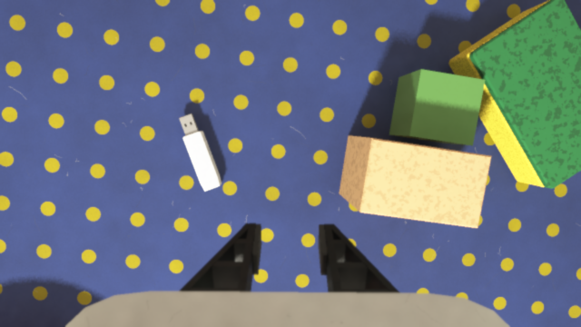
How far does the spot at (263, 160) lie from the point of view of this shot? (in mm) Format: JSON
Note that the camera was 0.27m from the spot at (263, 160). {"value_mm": 270}
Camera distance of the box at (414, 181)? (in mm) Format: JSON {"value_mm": 214}
